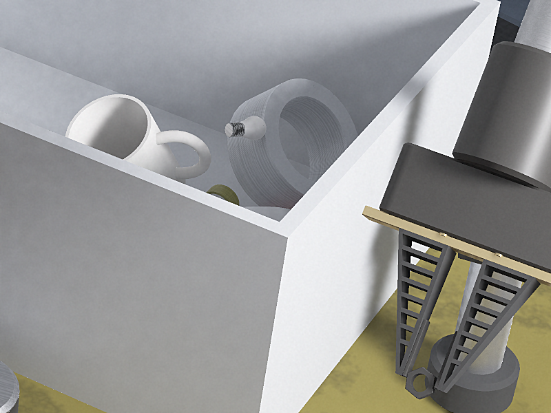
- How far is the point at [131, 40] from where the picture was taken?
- About 6.4 ft
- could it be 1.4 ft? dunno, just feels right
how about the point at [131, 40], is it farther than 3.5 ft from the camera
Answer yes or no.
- Yes
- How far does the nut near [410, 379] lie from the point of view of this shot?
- About 4 ft
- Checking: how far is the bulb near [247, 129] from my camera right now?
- About 5.7 ft
